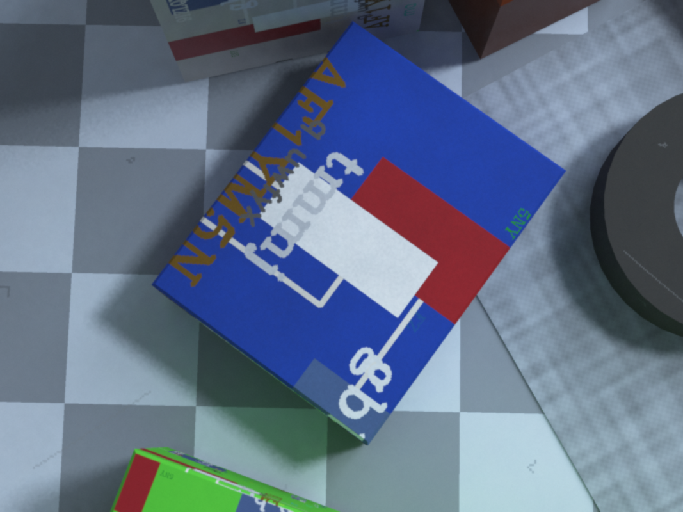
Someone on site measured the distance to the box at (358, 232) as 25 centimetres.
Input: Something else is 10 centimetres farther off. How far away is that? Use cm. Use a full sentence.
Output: It works out to 35 centimetres.
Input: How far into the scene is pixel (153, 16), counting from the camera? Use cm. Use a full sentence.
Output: Along the camera's viewing axis, pixel (153, 16) is 28.2 centimetres out.
